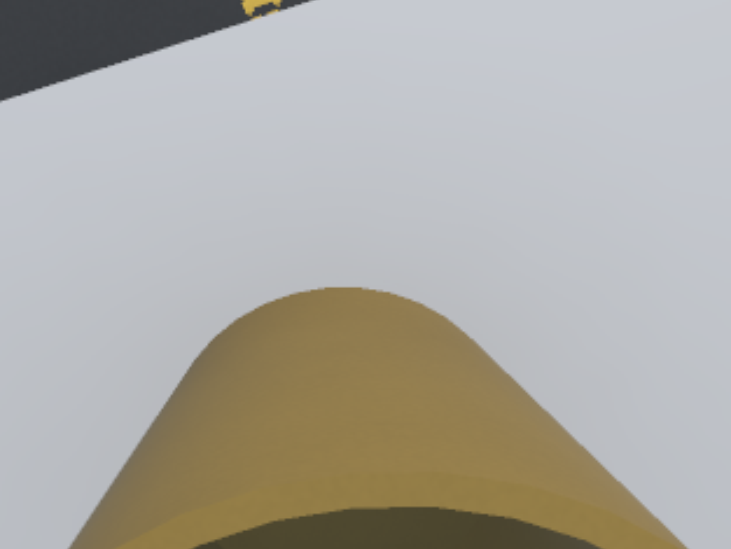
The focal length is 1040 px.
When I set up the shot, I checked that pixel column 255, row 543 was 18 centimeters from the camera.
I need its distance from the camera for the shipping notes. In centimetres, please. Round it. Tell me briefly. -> The depth of pixel column 255, row 543 is 18 centimeters.
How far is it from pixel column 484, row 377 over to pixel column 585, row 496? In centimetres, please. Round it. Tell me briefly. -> The Euclidean distance from pixel column 484, row 377 to pixel column 585, row 496 measures 4 centimeters.
